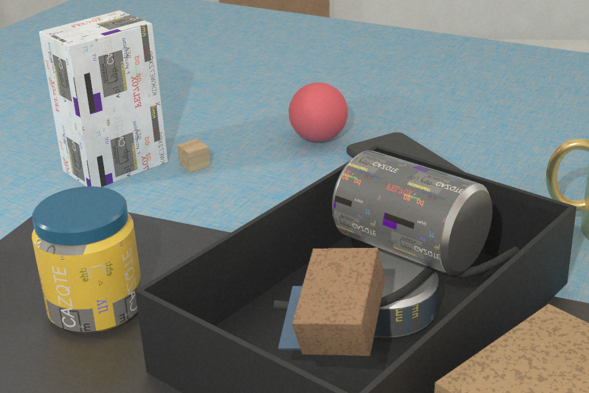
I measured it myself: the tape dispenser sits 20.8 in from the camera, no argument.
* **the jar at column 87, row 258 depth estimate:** 28.6 in
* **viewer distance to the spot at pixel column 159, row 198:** 38 in
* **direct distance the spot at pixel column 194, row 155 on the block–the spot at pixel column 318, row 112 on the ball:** 5.6 in
